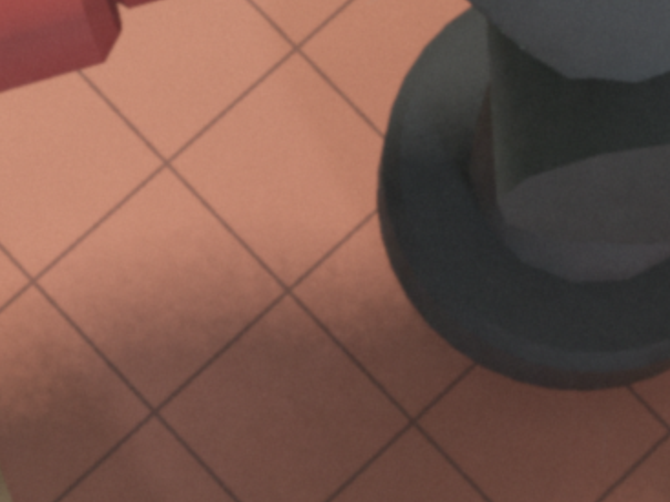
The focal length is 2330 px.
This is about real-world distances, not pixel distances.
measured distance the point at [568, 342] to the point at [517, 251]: 2.5 centimetres
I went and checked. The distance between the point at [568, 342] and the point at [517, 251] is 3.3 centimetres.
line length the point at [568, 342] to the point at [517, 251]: 3.3 centimetres
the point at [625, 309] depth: 74.3 centimetres
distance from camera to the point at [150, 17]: 80.8 centimetres
